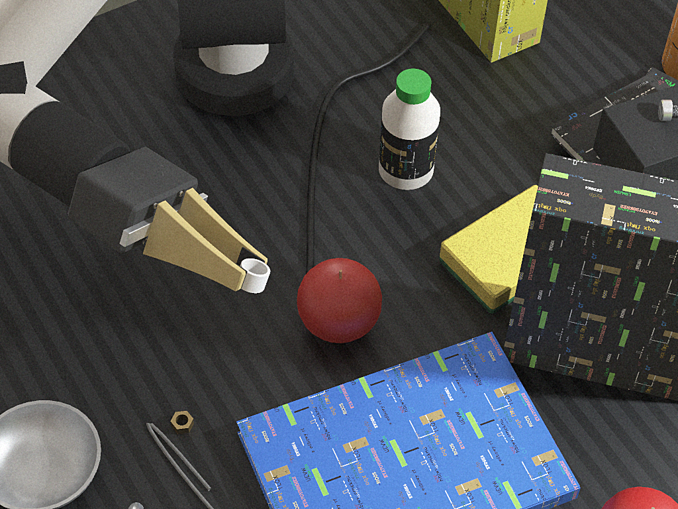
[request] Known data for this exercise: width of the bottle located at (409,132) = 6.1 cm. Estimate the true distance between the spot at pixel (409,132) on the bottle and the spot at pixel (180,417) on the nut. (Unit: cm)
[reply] 39 cm.
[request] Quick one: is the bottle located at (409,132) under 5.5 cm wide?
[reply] No.
